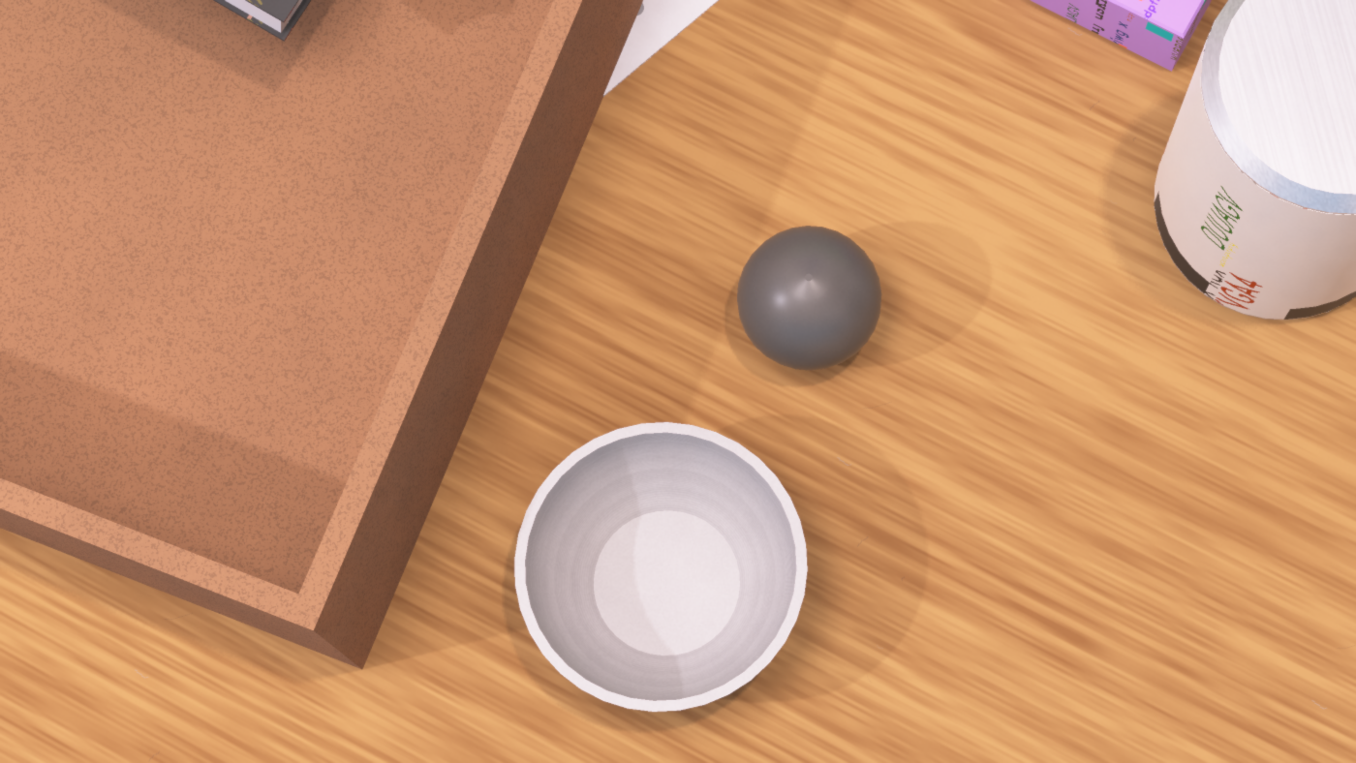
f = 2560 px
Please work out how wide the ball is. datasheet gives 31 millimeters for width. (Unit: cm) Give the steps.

True size = 3.1 cm (from the question)
There's nothing to calculate: the width is 3.1 cm.
